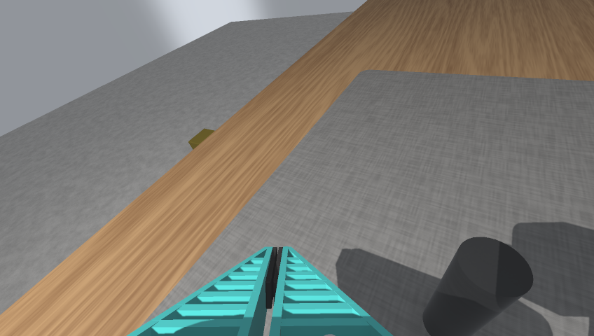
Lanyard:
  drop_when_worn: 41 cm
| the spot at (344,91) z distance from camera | 40 cm |
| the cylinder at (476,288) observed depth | 9 cm |
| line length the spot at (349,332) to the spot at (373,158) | 23 cm |
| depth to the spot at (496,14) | 52 cm |
